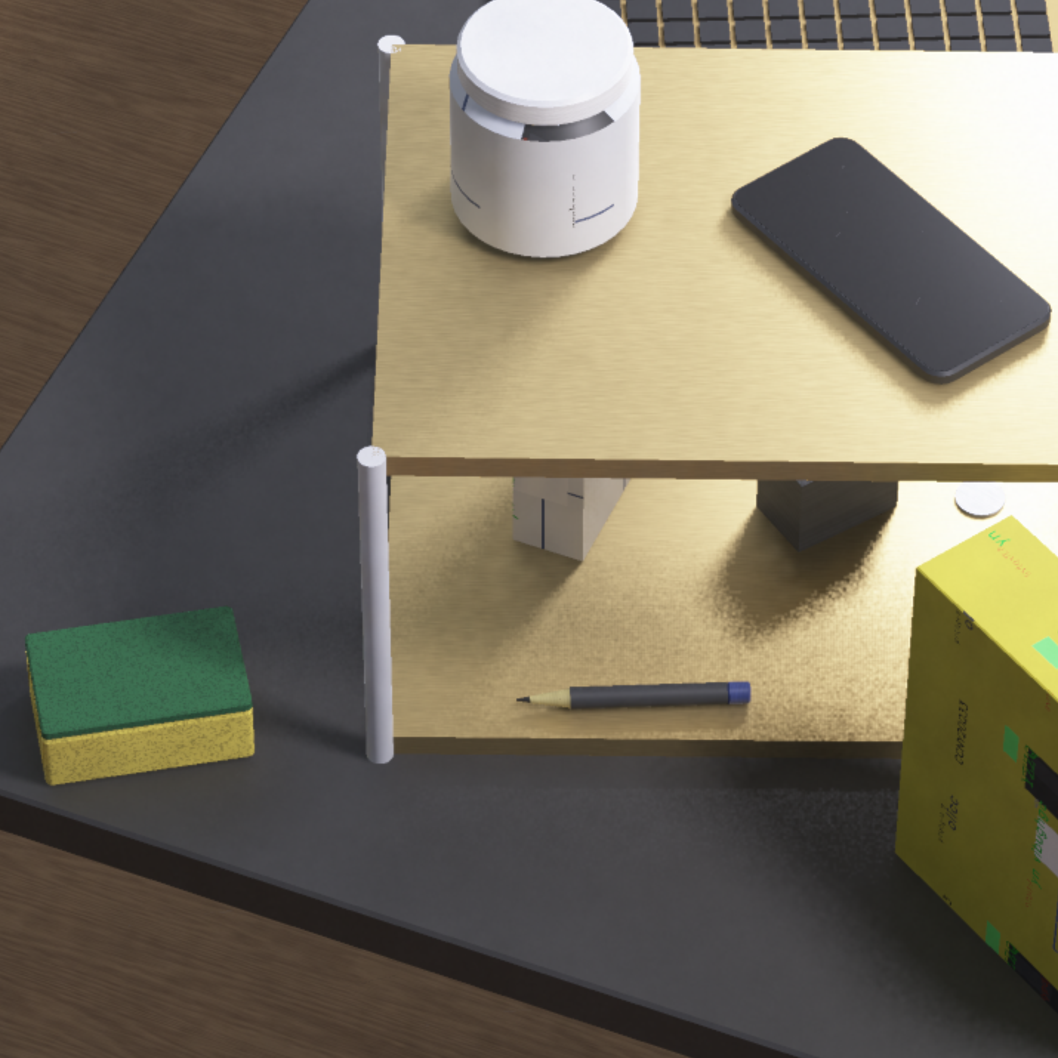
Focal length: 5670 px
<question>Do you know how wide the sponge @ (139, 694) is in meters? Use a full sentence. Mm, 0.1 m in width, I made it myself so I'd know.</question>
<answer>Width-wise, the sponge @ (139, 694) comes in at 0.1 m.</answer>
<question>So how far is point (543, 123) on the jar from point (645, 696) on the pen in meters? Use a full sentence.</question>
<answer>The Euclidean distance from point (543, 123) on the jar to point (645, 696) on the pen measures 0.29 m.</answer>
